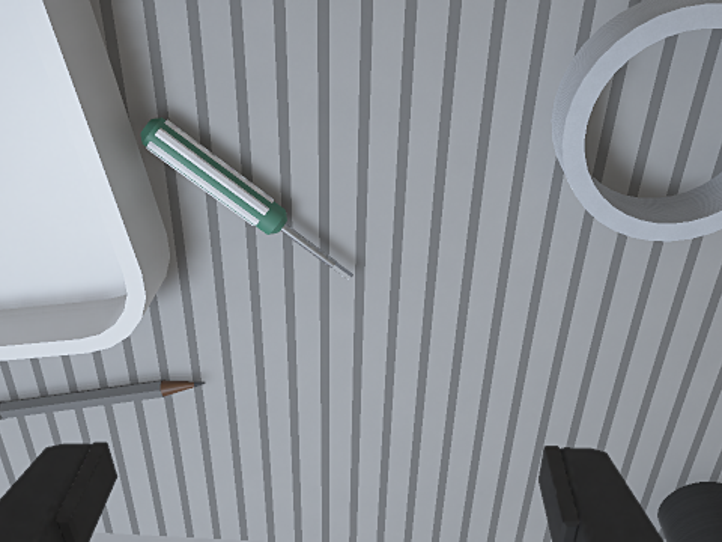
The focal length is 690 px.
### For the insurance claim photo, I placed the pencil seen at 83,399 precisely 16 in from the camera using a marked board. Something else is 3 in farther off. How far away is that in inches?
19

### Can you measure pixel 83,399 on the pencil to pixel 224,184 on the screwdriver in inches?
6.8

